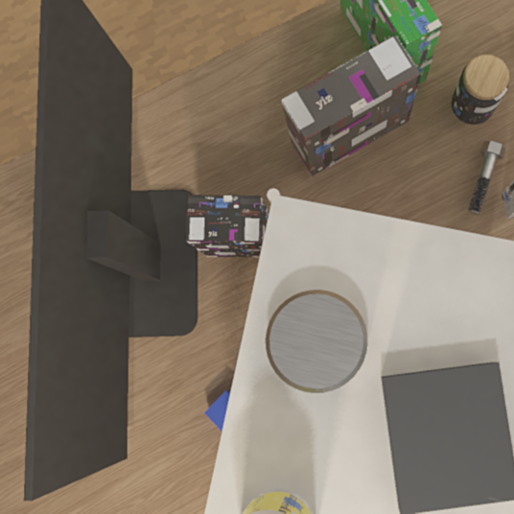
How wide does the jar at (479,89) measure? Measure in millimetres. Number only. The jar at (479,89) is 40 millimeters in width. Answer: 40
